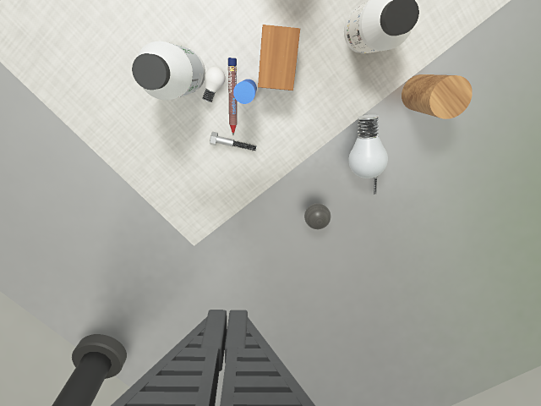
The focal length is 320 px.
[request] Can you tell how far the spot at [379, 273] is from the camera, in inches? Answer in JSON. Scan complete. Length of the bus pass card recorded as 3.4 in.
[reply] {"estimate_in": 20.7}
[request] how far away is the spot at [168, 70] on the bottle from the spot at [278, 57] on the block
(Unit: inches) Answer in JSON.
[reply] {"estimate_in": 4.8}
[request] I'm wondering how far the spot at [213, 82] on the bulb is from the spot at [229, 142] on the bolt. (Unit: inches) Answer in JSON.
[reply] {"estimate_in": 3.1}
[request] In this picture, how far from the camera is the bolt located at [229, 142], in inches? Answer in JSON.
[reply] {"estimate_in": 16.7}
